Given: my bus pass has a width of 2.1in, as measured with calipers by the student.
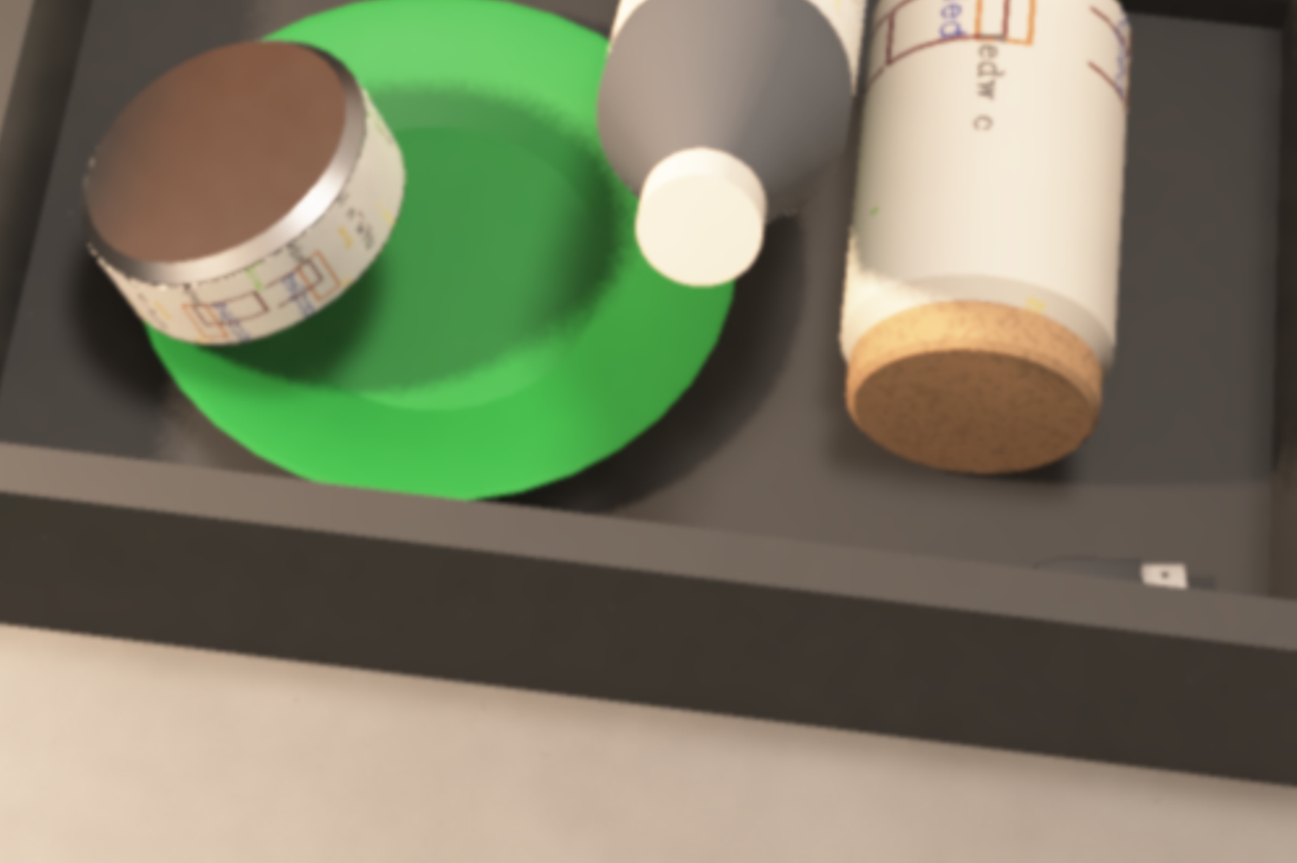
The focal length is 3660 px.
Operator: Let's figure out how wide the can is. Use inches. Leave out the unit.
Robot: 3.2
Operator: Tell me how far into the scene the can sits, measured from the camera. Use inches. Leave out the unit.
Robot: 38.2
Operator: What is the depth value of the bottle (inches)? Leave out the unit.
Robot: 35.8
